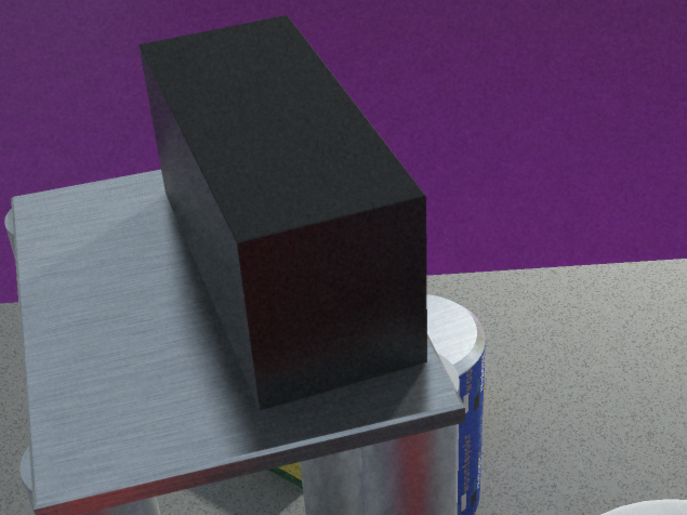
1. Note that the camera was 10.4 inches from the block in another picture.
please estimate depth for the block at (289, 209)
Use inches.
11.6 inches.
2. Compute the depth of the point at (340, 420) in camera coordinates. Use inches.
12.4 inches.
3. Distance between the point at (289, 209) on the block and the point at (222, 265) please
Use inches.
1.4 inches.
